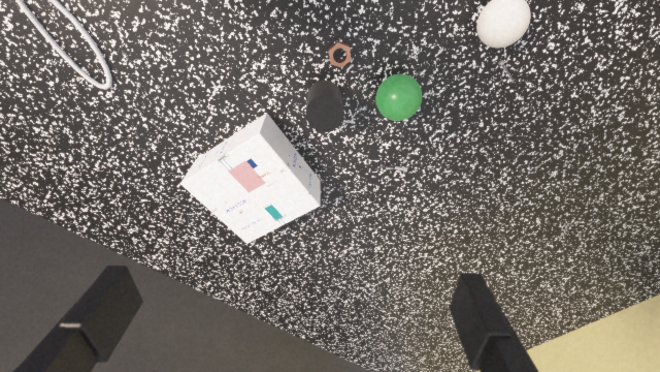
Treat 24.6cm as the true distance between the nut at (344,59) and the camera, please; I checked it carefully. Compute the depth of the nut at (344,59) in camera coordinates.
Using the given value, 24.6cm.

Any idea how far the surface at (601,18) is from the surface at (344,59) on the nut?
It comes to 19.9cm.

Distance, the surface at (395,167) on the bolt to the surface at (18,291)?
It comes to 48cm.

